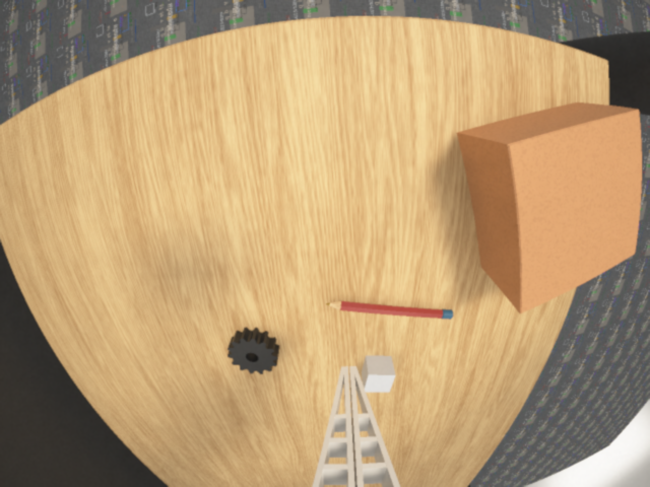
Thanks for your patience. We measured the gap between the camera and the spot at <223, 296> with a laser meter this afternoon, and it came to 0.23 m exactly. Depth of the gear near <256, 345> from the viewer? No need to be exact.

0.23 m

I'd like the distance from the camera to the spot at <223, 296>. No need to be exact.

0.23 m

